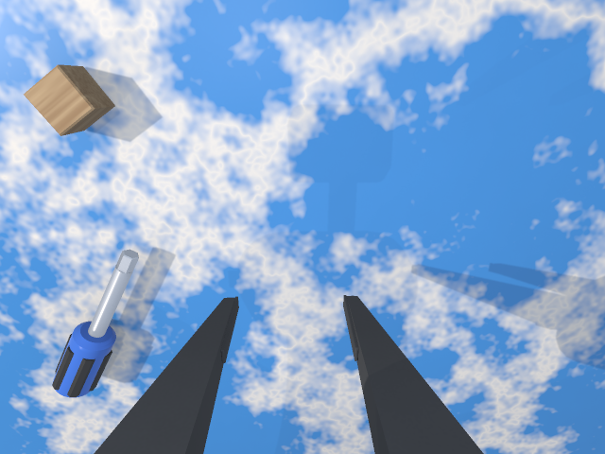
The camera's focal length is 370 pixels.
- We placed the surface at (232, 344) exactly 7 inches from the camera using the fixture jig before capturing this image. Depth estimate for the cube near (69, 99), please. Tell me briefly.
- 4.7 inches.
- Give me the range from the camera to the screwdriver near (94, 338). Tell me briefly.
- 6.3 inches.
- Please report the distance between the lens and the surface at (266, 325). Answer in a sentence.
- The depth is 6.9 inches.
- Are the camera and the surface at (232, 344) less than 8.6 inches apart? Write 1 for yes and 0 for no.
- 1
